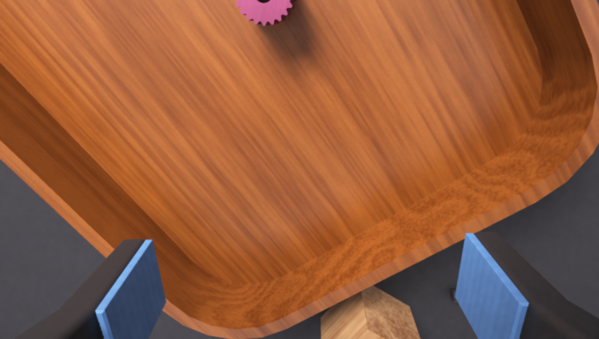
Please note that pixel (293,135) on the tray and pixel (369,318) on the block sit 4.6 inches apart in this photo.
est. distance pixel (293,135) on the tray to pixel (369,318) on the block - 4.6 inches
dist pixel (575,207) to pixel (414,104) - 4.9 inches
